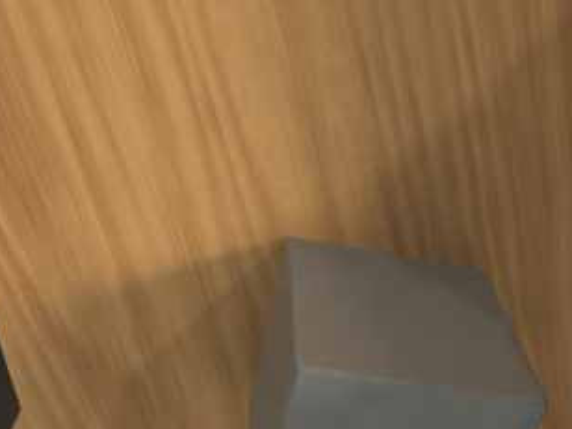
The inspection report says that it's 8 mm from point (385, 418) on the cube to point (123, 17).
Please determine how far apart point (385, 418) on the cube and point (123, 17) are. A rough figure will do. 8 mm can't be right. It looks like about 8 centimetres.
